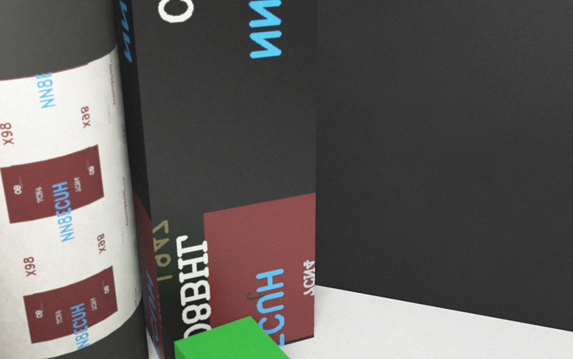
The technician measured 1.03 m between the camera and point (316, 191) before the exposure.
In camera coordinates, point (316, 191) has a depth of 1.03 m.
